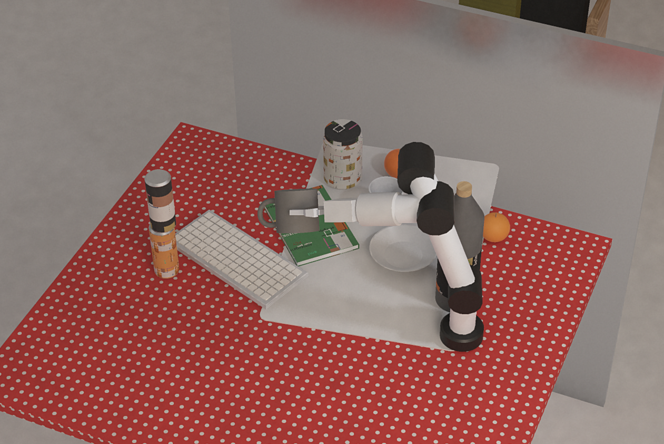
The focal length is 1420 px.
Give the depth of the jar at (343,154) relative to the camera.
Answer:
Roughly 3.14 m
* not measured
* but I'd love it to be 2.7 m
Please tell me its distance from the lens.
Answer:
Roughly 3.14 m
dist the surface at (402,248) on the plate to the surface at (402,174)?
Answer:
Roughly 0.54 m
